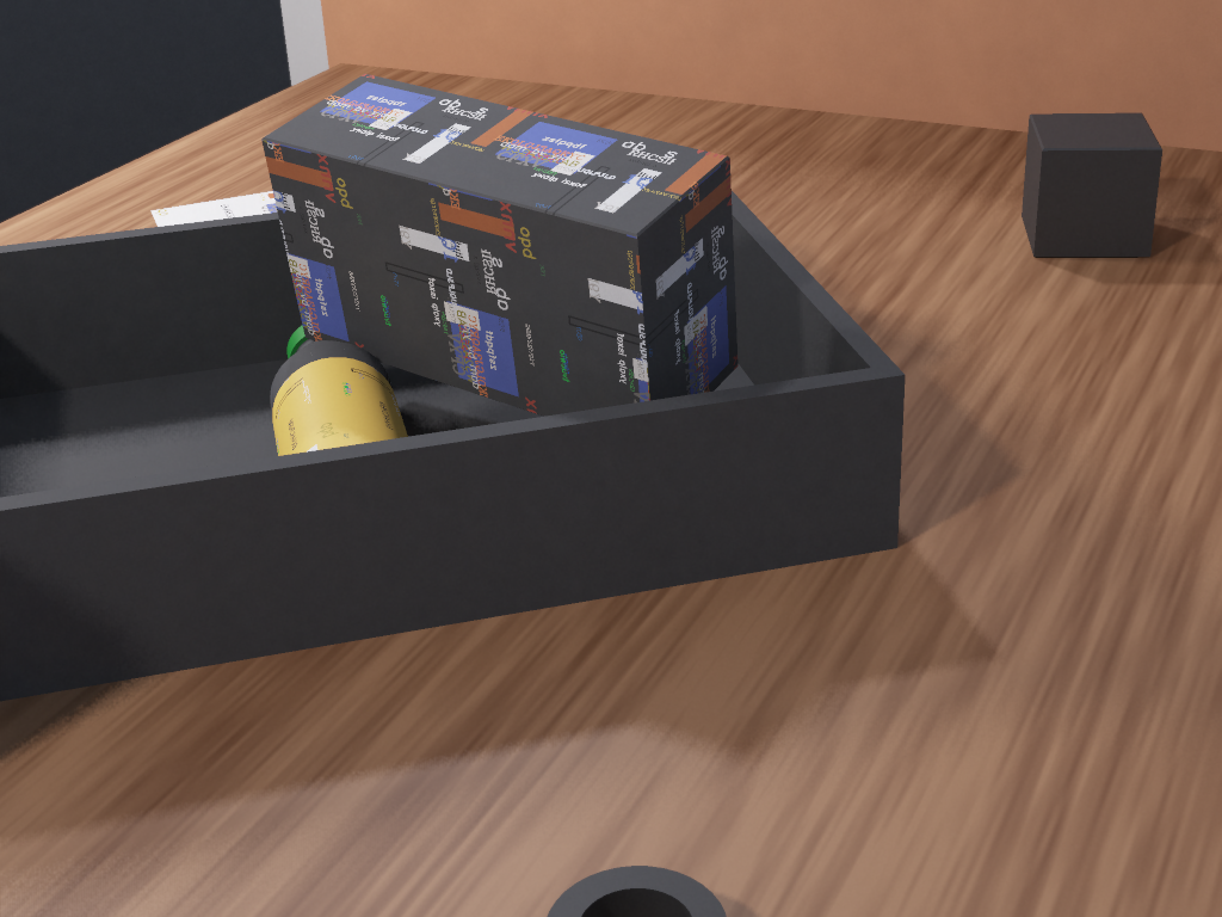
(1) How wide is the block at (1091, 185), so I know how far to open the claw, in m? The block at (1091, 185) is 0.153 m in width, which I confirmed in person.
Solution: 0.153
